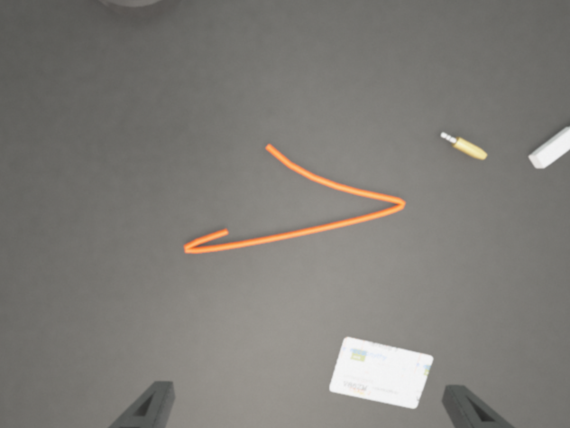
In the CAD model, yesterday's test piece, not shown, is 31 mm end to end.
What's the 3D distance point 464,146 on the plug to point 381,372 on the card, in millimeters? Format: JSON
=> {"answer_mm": 212}
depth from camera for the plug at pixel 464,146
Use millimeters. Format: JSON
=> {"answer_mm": 271}
